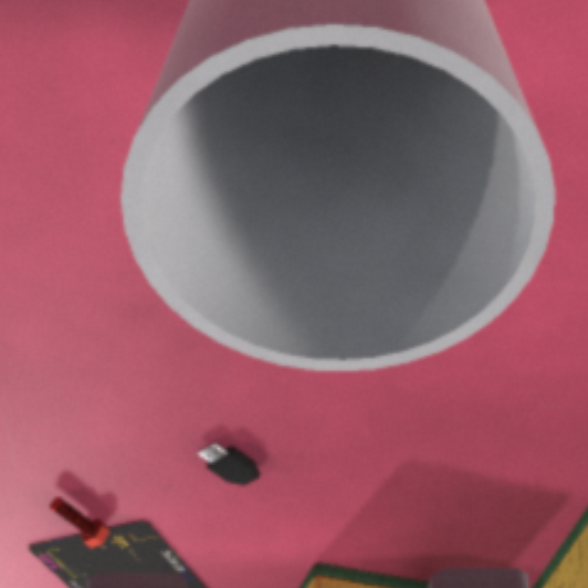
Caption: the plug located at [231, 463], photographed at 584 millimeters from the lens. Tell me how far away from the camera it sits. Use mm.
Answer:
584
